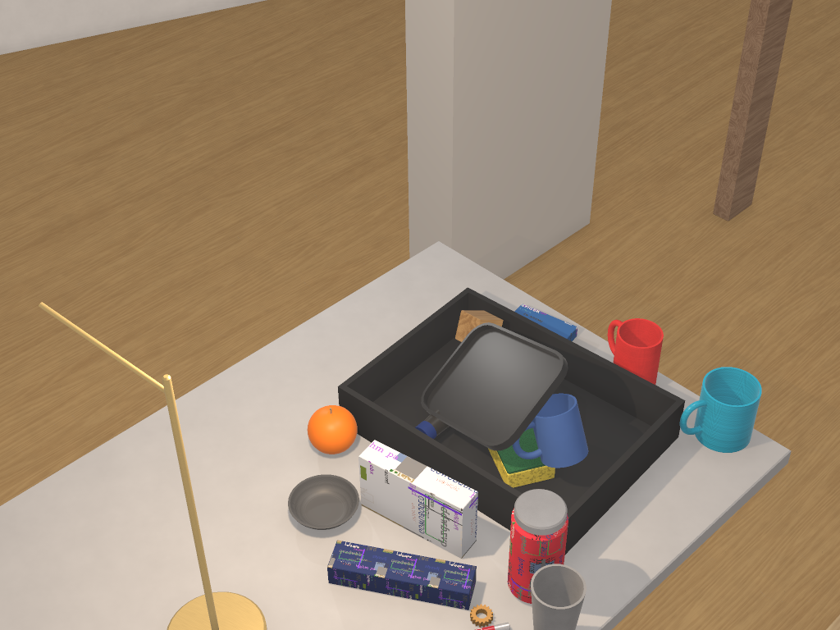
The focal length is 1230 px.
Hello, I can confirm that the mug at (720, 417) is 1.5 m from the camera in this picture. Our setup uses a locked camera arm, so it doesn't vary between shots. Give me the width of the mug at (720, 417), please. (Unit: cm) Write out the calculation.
Distance = 150.0 cm (given)
Edge pixels: (701, 393), (753, 425)
Apparent size = √((753 - 701)² + (425 - 393)²) = 61 px
Actual size = distance × apparent size / focal length = 150.0 × 61 / 1230 = 7.4 cm
